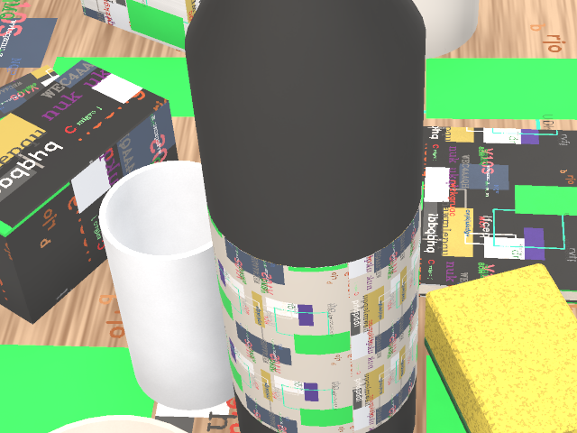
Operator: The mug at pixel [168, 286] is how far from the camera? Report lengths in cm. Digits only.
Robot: 55.3
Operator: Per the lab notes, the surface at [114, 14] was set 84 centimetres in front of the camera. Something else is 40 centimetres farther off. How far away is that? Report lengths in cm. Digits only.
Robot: 124
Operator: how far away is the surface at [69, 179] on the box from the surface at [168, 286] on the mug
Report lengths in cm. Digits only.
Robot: 11.6
